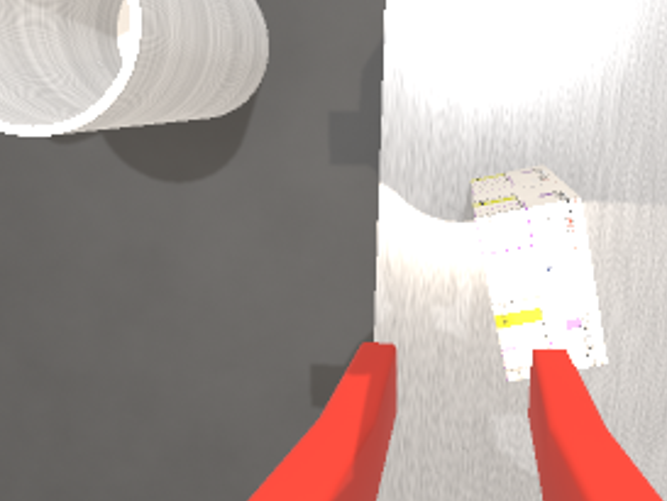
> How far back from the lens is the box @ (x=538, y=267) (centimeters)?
19 centimetres.
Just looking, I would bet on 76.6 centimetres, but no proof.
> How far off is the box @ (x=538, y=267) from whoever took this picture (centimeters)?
19 centimetres.
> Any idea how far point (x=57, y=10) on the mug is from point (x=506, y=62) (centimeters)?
19.2 centimetres.
